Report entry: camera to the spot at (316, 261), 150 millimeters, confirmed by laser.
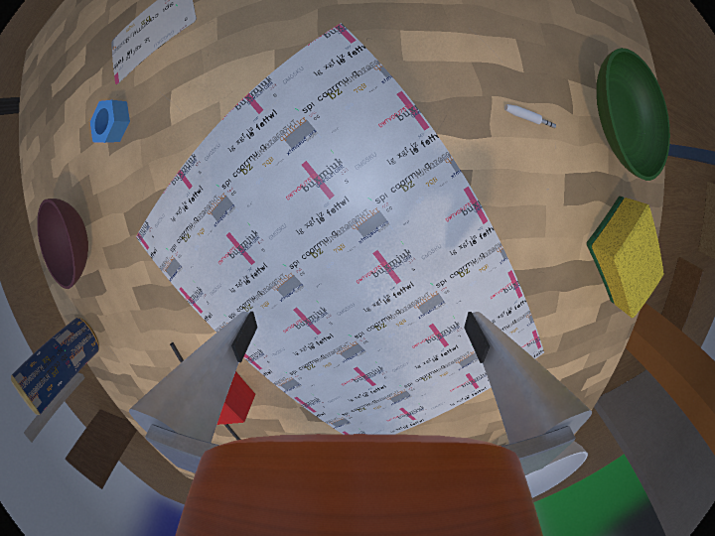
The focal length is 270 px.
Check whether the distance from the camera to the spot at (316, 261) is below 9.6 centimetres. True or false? false
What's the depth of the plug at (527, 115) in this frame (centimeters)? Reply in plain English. The camera is 10.8 centimetres from the plug at (527, 115).
